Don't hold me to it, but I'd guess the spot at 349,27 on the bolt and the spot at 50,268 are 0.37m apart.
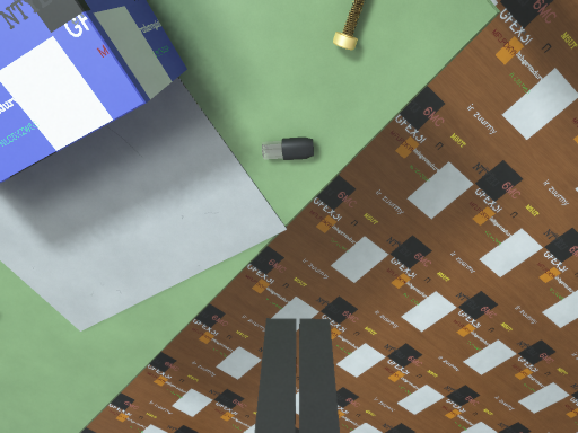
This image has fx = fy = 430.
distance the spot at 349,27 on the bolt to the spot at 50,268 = 0.34m.
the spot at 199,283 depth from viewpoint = 0.4m.
